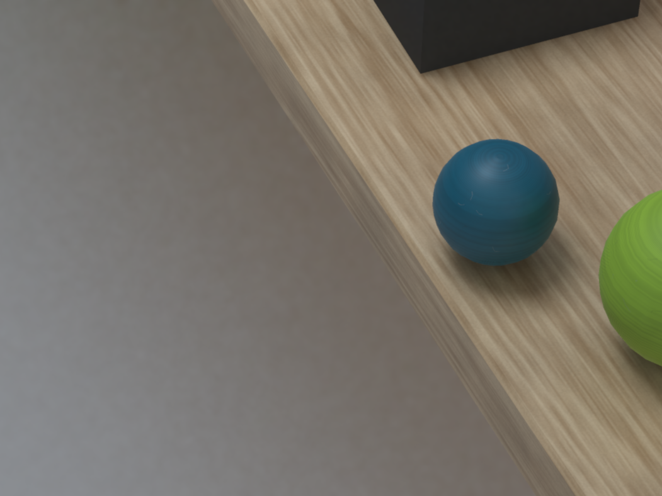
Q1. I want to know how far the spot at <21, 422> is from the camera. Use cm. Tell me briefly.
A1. 151.2 cm.

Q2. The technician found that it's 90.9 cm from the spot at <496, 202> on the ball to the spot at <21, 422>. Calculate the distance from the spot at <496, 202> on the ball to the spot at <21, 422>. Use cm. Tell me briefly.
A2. 90.9 cm, going by the figure you gave.

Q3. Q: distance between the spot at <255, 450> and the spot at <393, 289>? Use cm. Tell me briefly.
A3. 19.2 cm

